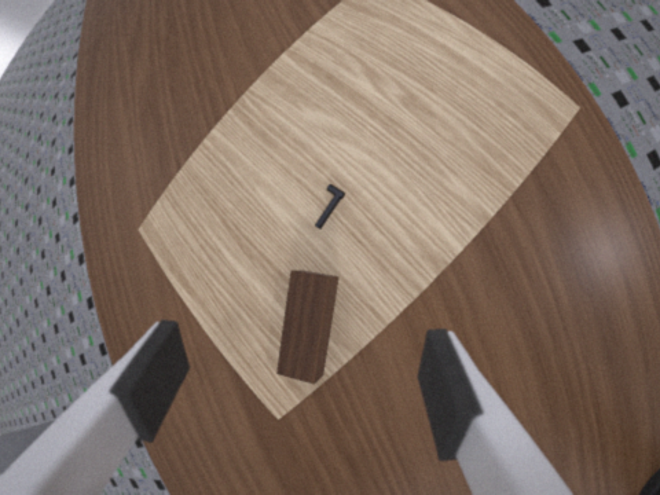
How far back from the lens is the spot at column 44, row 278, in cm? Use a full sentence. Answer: Along the camera's viewing axis, the spot at column 44, row 278 is 149.4 cm out.
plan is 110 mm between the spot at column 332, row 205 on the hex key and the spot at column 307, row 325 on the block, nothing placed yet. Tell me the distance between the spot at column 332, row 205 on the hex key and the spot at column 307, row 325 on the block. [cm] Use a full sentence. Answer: Between the spot at column 332, row 205 on the hex key and the spot at column 307, row 325 on the block, the distance is 10.8 cm.
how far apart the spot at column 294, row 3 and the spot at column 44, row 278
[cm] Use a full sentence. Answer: A string stretched from the spot at column 294, row 3 to the spot at column 44, row 278 would measure 213.8 cm.
